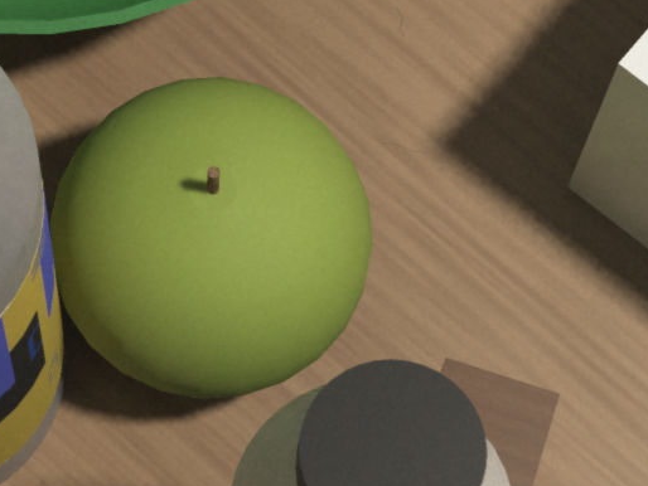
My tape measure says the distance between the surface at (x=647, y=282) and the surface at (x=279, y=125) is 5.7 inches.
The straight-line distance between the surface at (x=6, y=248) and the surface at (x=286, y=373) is 6 inches.
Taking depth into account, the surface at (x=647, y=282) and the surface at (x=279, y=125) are 5.7 inches apart.
